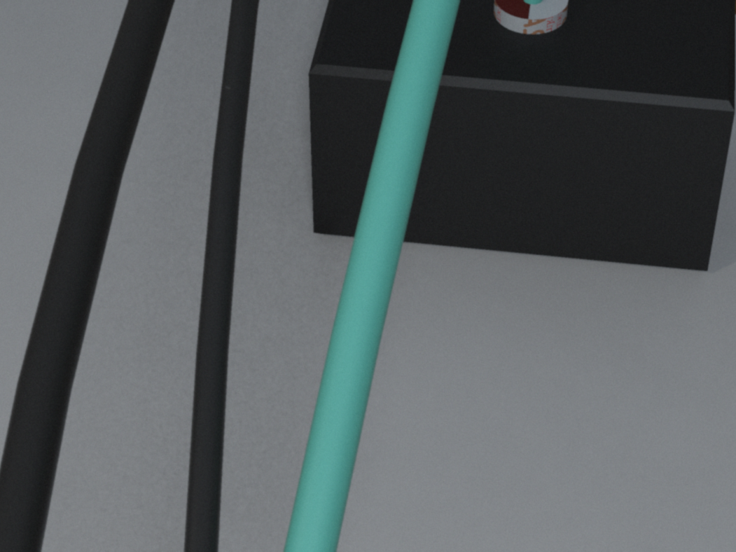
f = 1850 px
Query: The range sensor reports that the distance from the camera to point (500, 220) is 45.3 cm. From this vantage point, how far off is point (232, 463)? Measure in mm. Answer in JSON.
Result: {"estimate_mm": 413}
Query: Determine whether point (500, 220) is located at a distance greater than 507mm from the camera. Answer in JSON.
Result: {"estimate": false}
